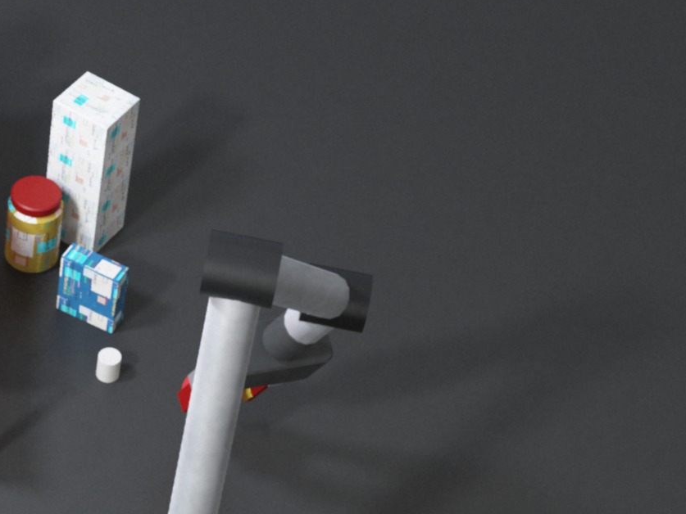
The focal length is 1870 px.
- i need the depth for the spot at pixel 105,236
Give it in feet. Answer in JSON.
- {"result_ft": 7.6}
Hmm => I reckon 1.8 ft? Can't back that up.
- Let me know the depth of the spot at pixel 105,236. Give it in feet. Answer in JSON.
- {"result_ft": 7.6}
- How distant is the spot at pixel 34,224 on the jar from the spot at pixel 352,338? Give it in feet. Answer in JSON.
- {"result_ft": 1.4}
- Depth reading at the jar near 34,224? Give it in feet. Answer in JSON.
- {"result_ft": 7.3}
